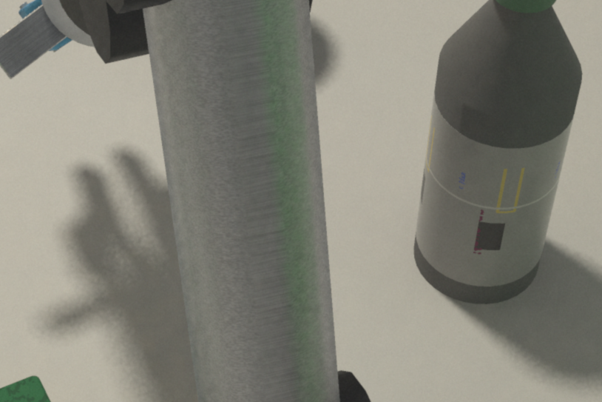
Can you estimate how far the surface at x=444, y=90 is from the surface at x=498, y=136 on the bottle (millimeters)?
33 mm

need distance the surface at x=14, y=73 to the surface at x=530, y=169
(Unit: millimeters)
246 mm

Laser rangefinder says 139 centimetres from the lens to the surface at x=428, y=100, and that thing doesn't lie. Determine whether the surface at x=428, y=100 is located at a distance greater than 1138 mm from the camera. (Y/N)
Y

